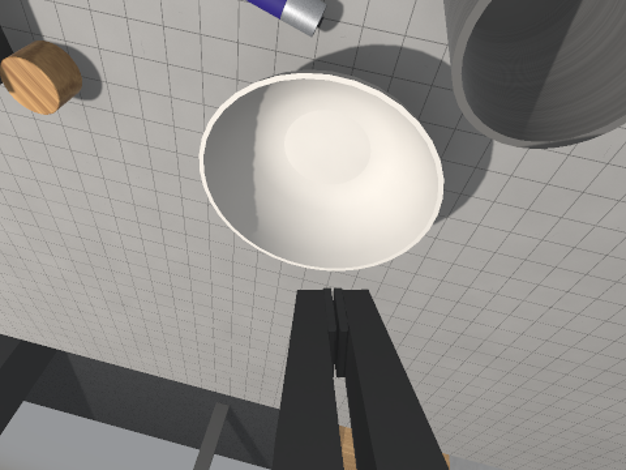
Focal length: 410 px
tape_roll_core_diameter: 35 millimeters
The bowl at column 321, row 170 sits 310 millimeters from the camera.
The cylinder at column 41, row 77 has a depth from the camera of 265 millimeters.
